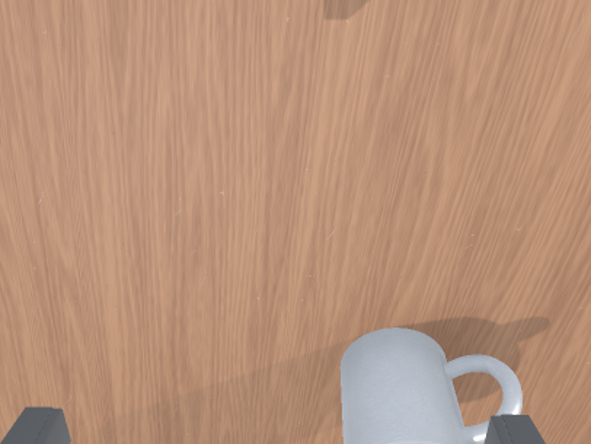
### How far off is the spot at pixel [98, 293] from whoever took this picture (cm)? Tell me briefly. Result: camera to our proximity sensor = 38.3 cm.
It's roughly 34.3 cm from the lens.

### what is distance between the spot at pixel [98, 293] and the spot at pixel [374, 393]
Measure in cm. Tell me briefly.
Estimated: 17.9 cm.

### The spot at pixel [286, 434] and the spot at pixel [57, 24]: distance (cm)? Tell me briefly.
They're about 30.7 cm apart.

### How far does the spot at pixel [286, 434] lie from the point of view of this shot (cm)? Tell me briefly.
Somewhere near 40.4 cm.

